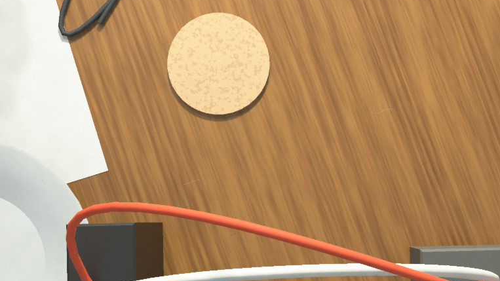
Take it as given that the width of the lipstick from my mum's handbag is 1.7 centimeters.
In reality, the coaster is 9.3 centimeters wide.
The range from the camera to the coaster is 89.6 centimeters.
